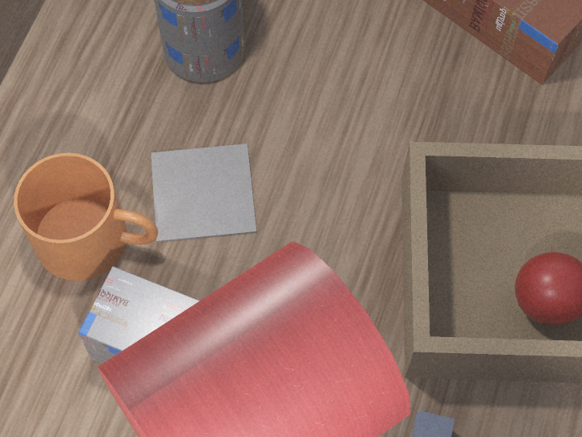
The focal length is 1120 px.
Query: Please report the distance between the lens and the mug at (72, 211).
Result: Roughly 106.5 cm.
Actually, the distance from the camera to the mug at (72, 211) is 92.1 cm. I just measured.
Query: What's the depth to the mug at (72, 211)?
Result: 92.1 cm.
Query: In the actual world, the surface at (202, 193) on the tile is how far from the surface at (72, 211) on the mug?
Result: Roughly 10.9 cm.
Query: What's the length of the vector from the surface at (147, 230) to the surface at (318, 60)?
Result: Roughly 23.7 cm.
